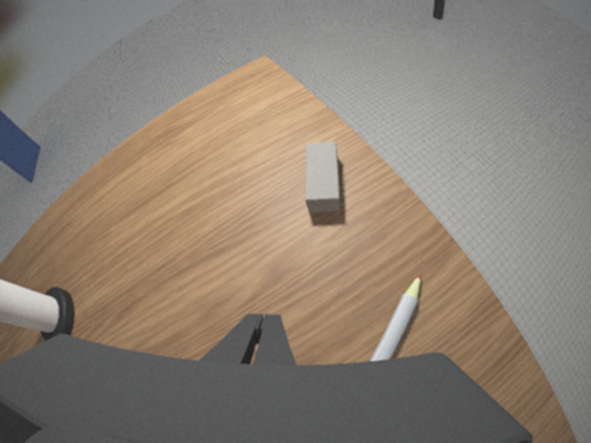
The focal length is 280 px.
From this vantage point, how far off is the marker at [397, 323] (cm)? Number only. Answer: 21.6
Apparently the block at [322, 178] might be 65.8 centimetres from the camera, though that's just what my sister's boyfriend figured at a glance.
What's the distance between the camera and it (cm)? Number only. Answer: 27.5
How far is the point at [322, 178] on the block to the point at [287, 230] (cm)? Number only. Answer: 6.5
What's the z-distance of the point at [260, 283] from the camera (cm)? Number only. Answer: 27.1
